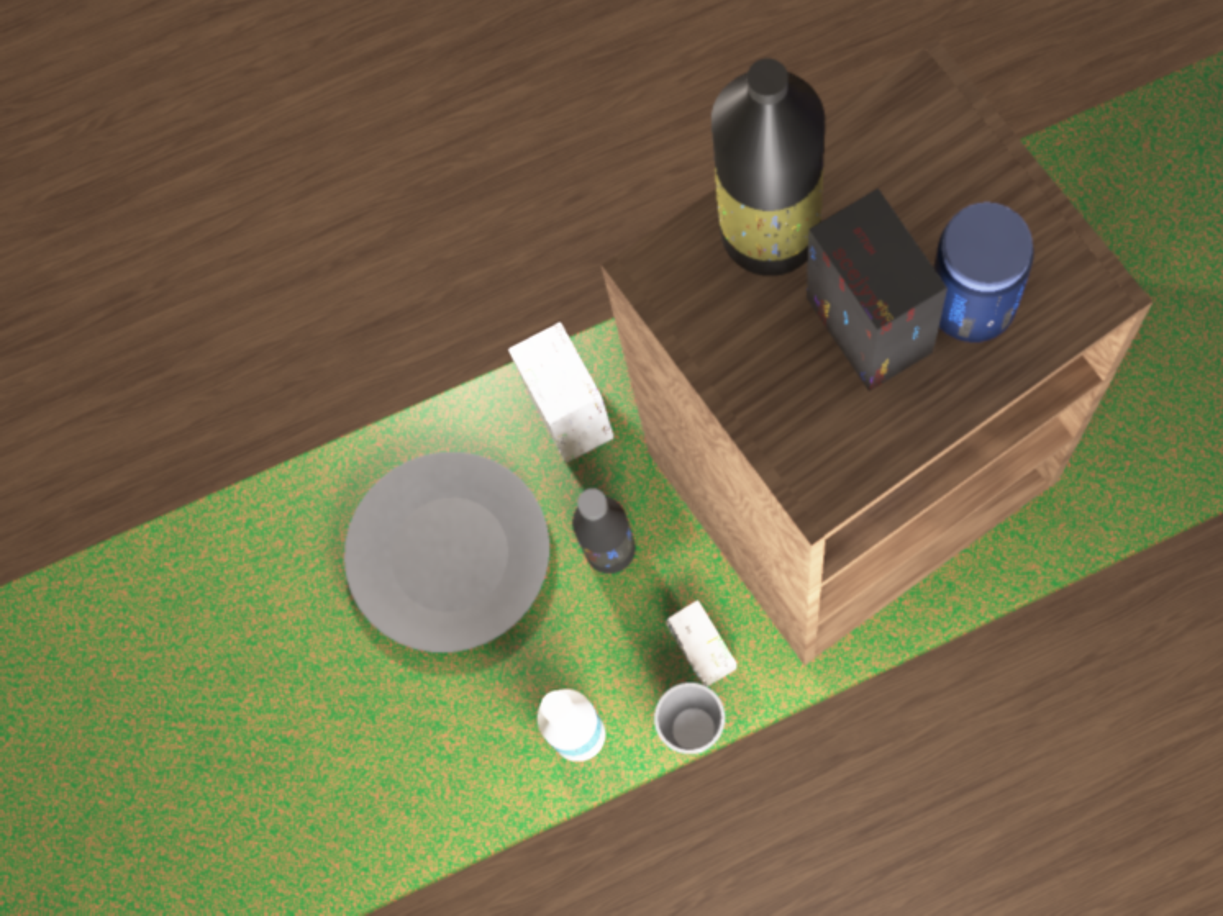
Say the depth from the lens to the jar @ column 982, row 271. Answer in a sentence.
The z-distance from the camera to the jar @ column 982, row 271 is 1.64 m.
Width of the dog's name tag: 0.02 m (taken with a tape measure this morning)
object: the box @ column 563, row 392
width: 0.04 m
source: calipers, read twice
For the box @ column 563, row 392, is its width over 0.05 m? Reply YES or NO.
NO
